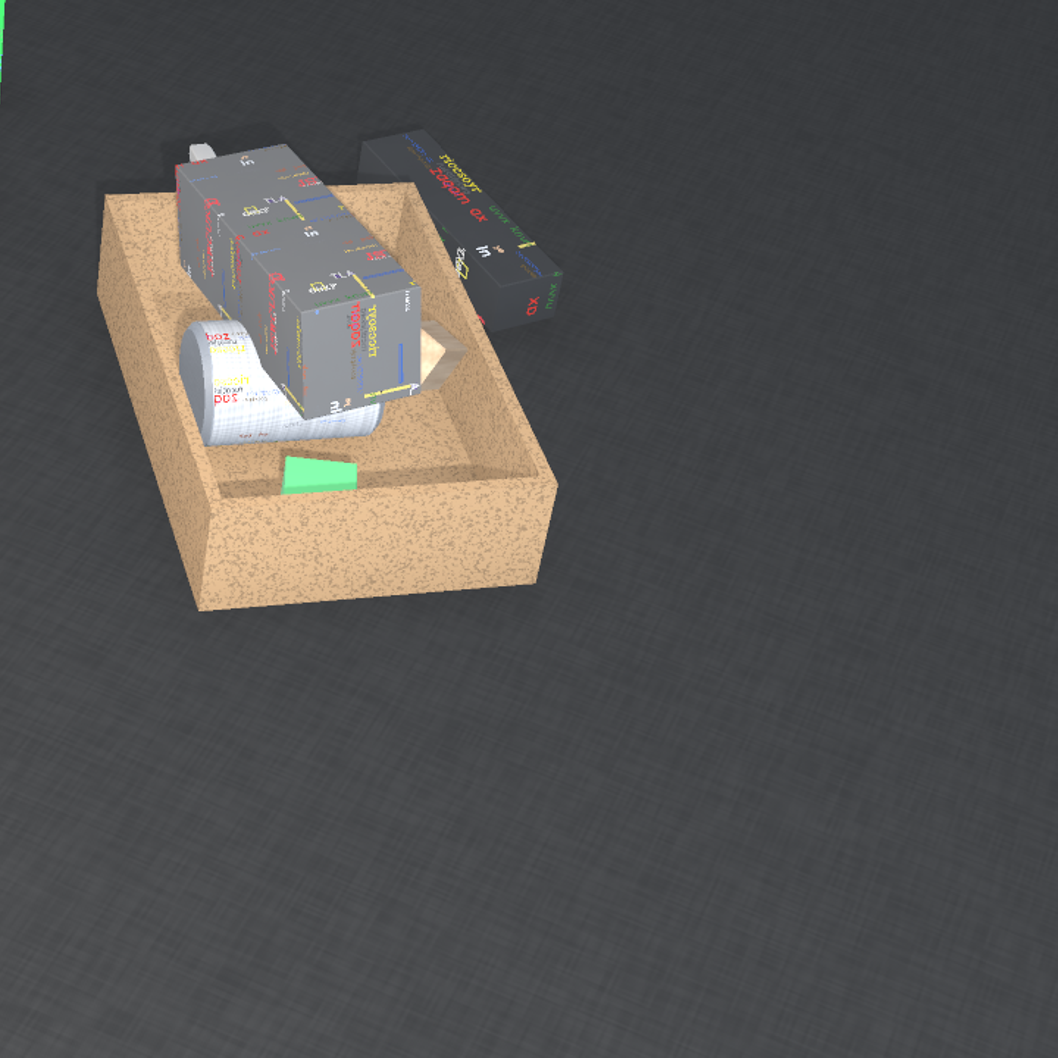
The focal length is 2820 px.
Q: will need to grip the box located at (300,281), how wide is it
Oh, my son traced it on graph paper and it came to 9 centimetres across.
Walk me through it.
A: Real size ≈ 9.0 cm (from the question)
So the width is 9.0 cm.
